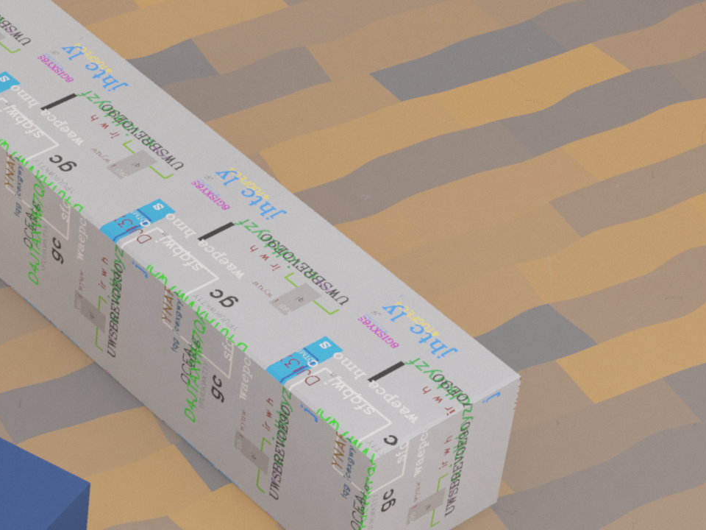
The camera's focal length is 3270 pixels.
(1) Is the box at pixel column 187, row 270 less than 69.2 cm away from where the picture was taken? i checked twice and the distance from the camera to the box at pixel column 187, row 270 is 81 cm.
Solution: no
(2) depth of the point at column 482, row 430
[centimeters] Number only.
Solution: 79.7
